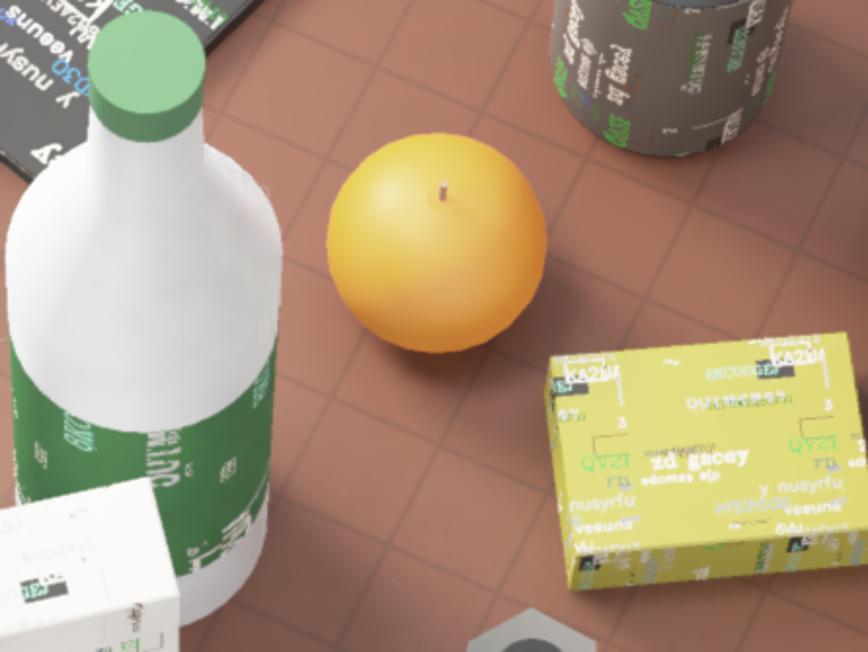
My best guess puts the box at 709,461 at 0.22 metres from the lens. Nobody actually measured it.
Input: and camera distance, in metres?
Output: 1.7
